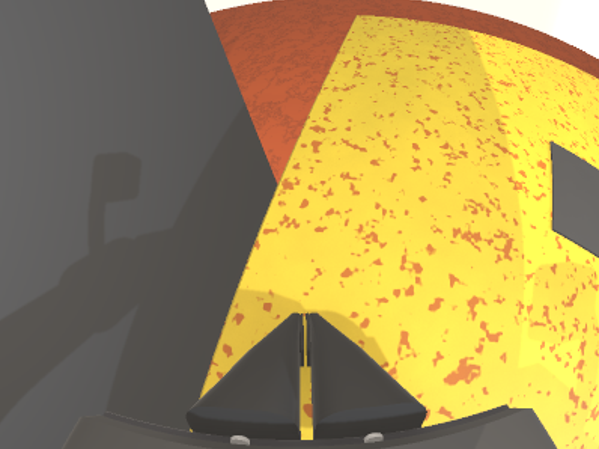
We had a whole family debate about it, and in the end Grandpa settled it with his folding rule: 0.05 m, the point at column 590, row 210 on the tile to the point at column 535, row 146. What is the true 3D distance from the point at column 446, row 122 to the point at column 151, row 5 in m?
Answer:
0.29
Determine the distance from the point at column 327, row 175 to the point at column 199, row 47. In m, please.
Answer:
0.28
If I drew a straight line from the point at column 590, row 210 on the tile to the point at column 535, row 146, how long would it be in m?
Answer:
0.05
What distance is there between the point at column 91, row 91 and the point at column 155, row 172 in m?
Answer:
0.12
